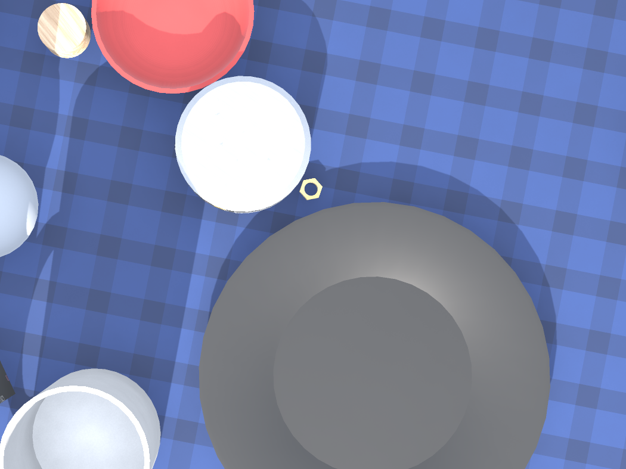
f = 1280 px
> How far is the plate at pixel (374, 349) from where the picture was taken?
Approximately 825 mm.
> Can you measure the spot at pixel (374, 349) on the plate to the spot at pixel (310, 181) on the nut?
Approximately 116 mm.
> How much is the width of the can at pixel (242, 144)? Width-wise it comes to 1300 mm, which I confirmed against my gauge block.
1300 mm can't be right. It looks like about 84 mm.
